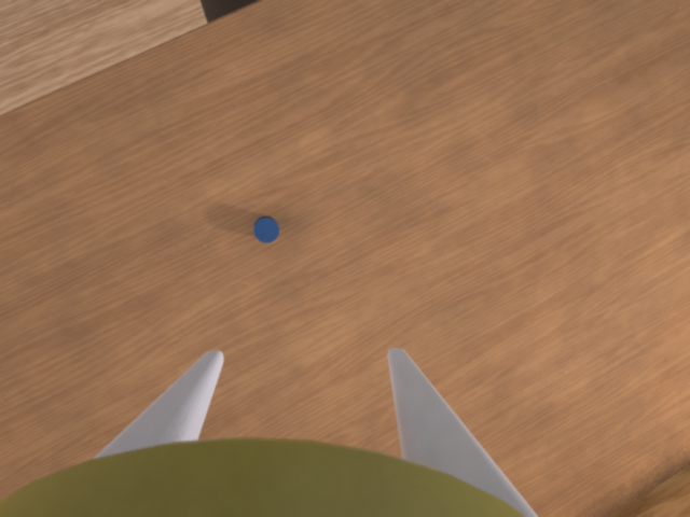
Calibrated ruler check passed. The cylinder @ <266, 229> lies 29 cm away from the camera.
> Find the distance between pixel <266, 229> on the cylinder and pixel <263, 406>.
Approx. 14.5 cm
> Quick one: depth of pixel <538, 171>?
Approx. 34.4 cm
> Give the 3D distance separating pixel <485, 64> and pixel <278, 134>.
Approx. 16.6 cm
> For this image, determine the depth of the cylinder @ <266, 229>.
29 cm
